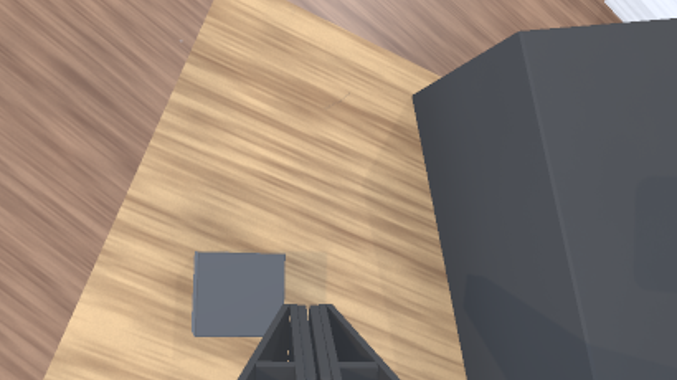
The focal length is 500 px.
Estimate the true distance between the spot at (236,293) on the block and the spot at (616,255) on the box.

Around 12.4cm

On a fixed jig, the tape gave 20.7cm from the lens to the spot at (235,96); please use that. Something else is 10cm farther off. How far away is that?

30.7cm

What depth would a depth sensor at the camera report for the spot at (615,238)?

Around 17.3cm

